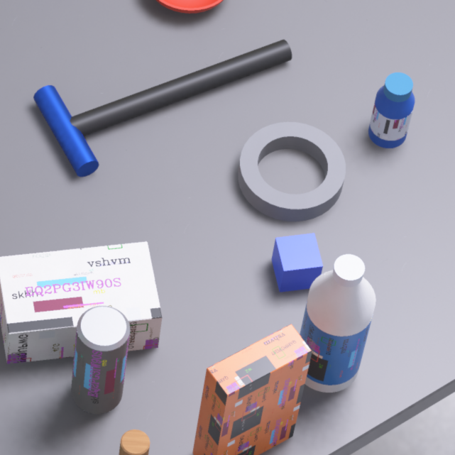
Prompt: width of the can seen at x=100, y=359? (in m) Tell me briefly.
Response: Around 0.05 m, I'd say.

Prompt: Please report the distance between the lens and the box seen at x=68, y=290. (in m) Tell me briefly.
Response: Somewhere near 2.91 m.

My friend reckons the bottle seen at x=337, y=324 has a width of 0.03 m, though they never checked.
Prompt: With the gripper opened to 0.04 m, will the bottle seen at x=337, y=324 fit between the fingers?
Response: No.

